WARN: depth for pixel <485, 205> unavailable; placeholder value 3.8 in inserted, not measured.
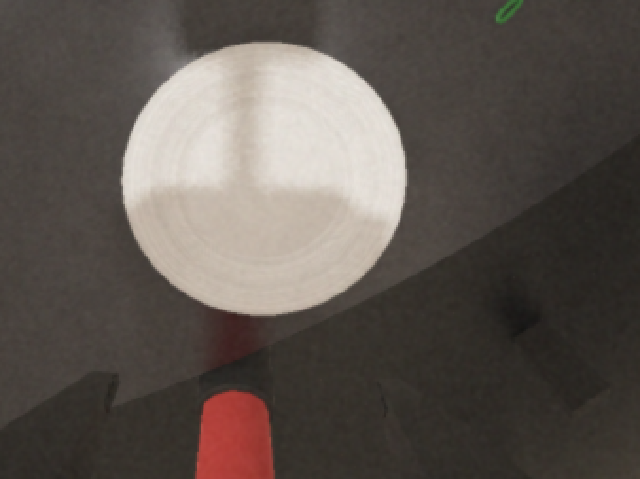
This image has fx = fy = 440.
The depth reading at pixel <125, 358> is 17.3 in.
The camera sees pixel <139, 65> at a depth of 12.8 in.
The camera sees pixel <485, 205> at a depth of 17.1 in.
